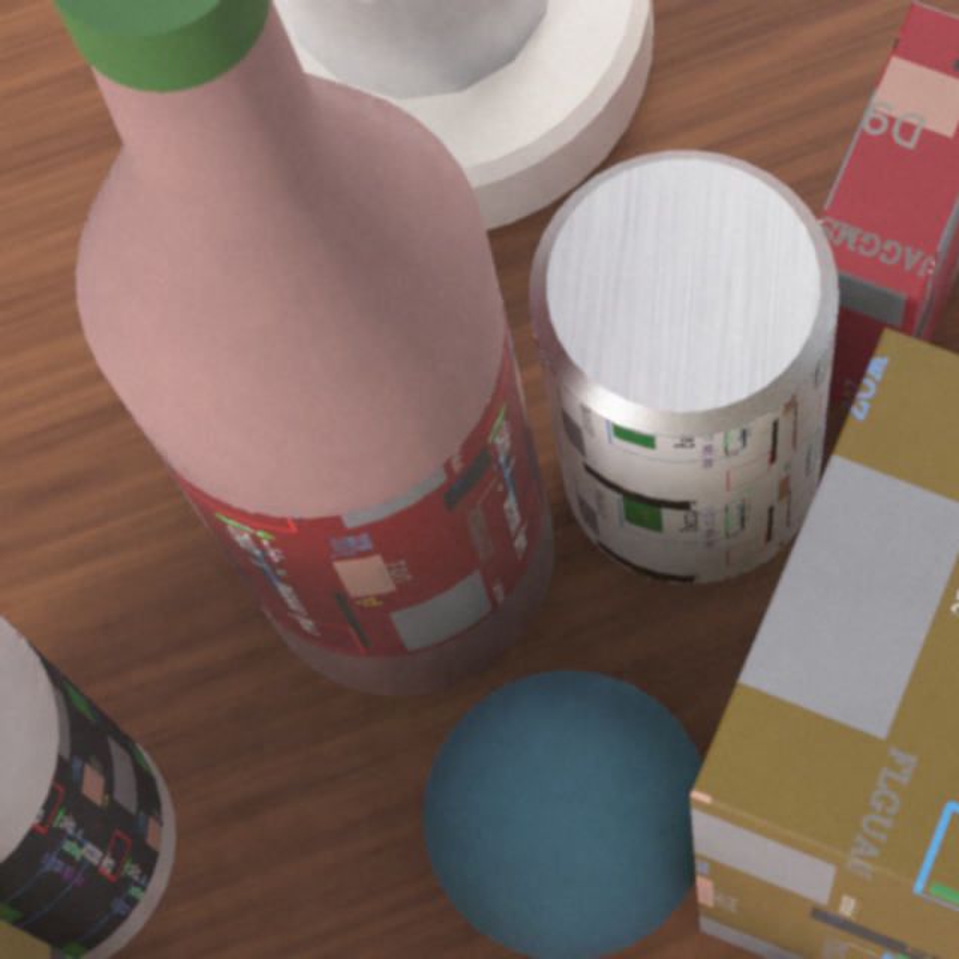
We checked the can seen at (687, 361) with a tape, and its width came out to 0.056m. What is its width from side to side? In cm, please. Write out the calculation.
Actual size ≈ 5.6 cm (as stated)
Answer: 5.6 cm
